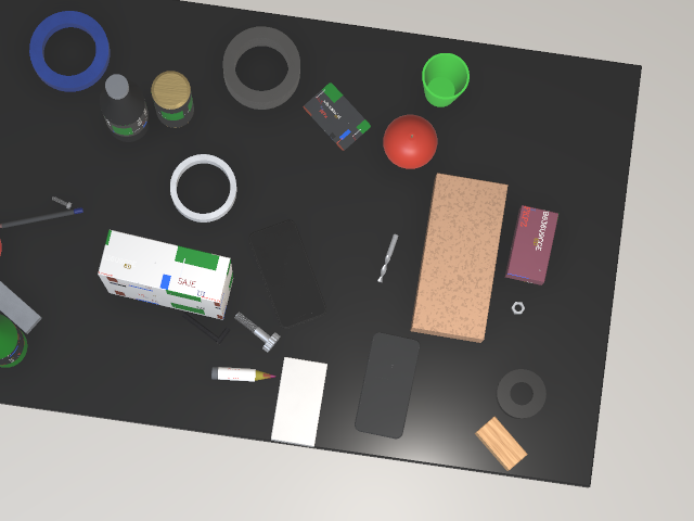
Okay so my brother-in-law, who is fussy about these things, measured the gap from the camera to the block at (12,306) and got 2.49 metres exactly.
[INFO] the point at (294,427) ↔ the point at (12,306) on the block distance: 0.35 metres
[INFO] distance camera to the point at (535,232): 2.51 metres
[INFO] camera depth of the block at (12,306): 2.49 metres
